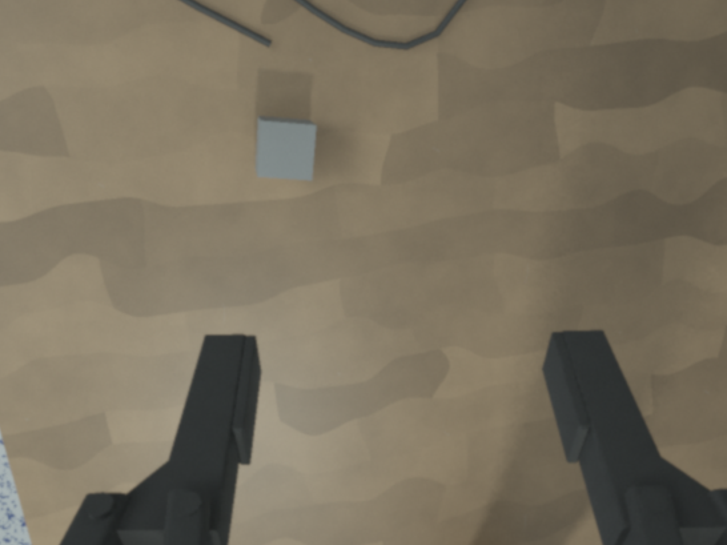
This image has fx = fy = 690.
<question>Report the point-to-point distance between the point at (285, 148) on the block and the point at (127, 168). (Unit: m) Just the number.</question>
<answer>0.109</answer>
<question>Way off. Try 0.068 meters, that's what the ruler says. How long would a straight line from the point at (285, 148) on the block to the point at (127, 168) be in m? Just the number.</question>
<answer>0.068</answer>
